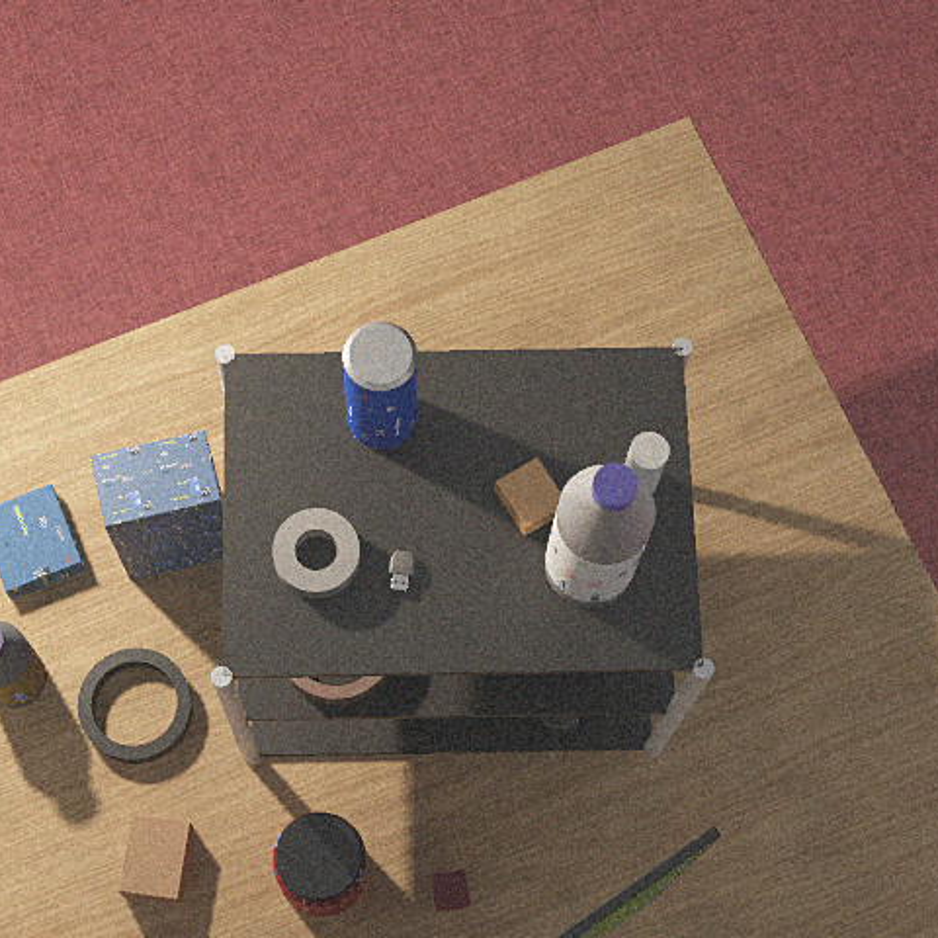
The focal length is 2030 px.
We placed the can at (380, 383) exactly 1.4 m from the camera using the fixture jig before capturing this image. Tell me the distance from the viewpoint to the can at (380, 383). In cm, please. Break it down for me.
Distance from the camera = 140.0 cm (as stated)
So the depth is 140.0 cm.
